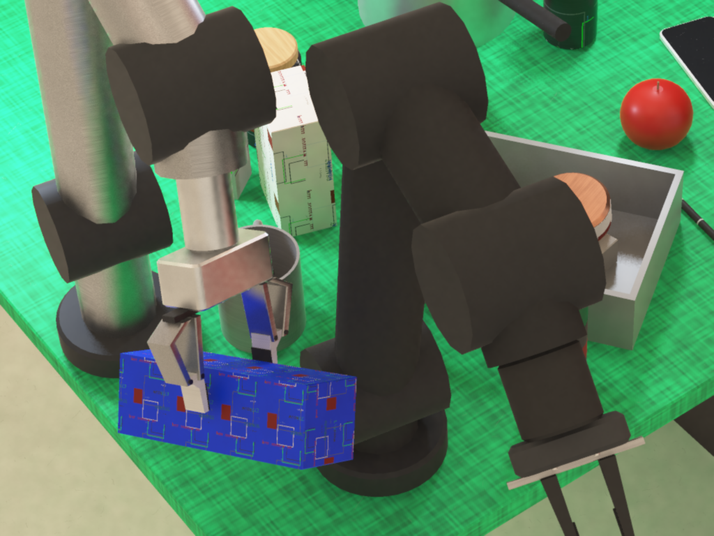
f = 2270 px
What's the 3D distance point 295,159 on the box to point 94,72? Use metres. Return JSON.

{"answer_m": 0.39}

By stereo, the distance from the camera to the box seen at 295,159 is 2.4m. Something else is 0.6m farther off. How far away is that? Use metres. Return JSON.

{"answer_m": 3}

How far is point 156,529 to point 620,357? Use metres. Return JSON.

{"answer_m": 1.25}

